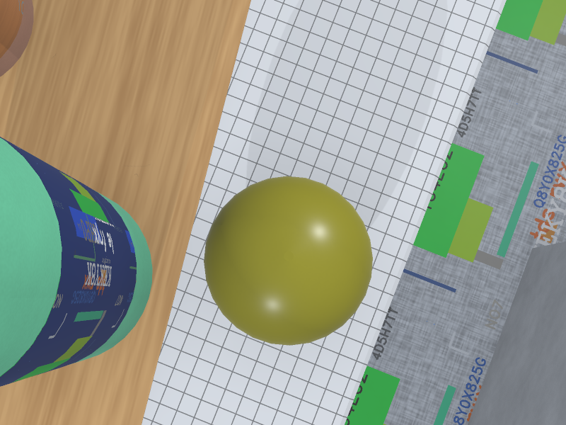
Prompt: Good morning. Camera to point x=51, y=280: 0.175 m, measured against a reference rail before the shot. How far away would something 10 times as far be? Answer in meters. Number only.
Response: 1.75

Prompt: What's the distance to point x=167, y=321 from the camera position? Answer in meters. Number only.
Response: 0.305

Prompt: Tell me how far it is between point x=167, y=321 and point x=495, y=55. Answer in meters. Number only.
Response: 0.876

